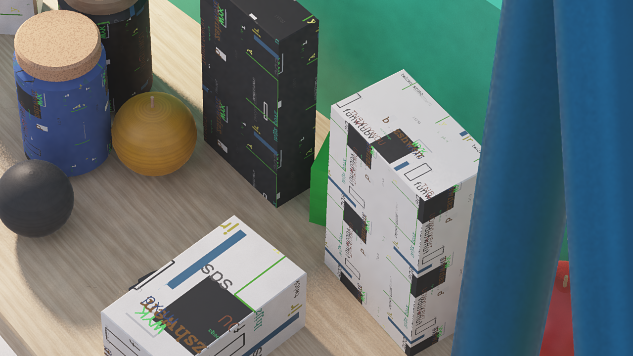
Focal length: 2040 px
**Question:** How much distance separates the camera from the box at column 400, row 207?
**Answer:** 52 in.

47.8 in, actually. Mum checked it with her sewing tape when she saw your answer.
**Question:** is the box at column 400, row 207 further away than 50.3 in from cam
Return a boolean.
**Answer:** False

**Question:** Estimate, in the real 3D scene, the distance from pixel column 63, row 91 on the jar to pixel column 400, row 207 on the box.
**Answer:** 9.9 in.

